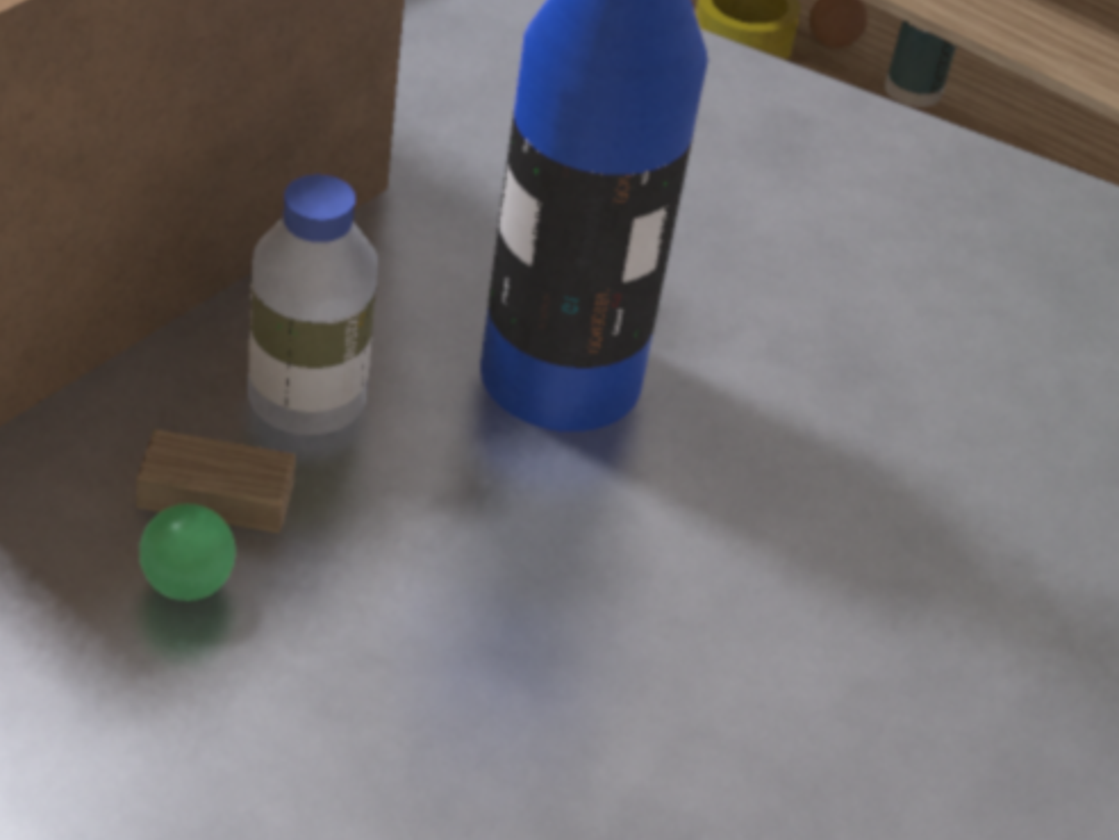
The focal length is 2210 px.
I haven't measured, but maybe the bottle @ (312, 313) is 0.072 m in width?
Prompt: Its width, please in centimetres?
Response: ~5.3 cm

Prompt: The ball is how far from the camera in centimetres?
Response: ~89.7 cm

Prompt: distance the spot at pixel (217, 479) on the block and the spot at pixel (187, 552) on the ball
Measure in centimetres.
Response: ~5.8 cm

